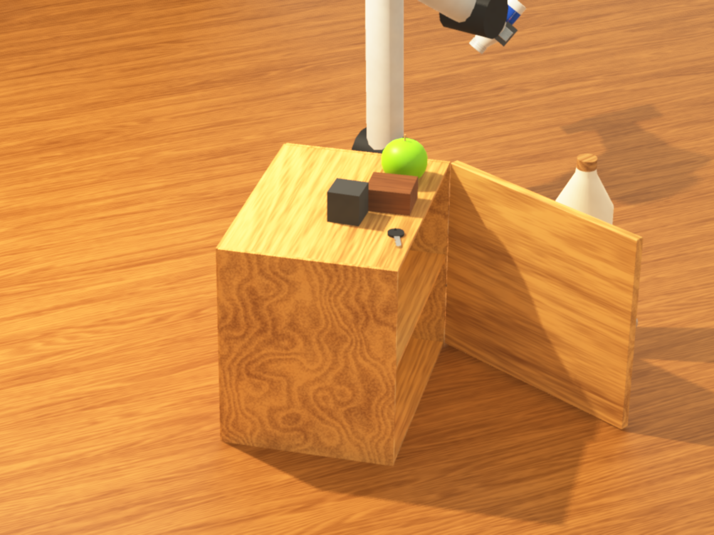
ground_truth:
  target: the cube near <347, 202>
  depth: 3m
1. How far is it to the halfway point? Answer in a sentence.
Going by the figure you gave, it's 1.5m.
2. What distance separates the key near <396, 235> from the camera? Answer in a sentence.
It's 2.98m away.
